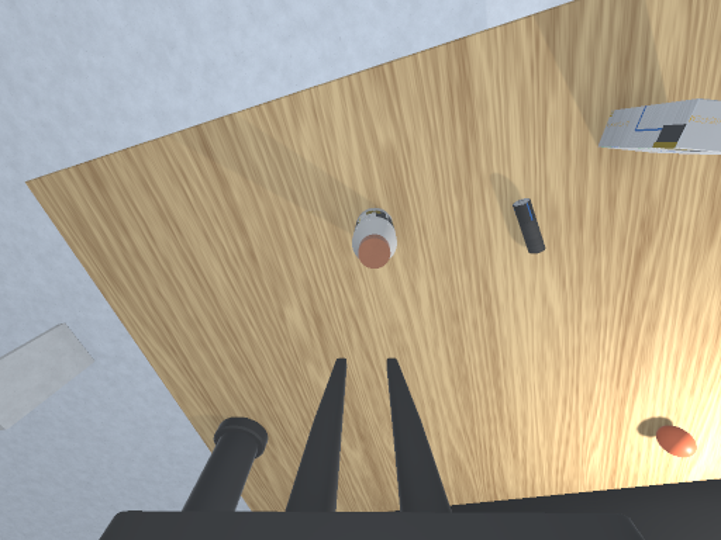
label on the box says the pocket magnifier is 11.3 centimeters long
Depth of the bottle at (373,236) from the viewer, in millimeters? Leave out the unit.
267
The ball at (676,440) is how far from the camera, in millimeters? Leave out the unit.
434
